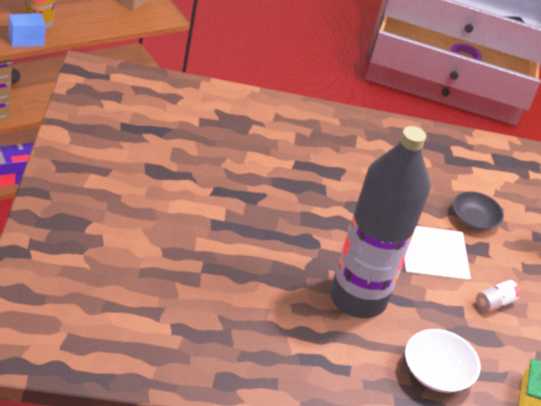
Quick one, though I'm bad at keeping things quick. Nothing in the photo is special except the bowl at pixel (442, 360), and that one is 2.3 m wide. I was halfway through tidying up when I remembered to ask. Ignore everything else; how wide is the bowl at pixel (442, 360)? That 2.3 m doesn't fit this picture. I'd estimate 0.1 m.
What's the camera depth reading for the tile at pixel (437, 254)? 1.72 m.
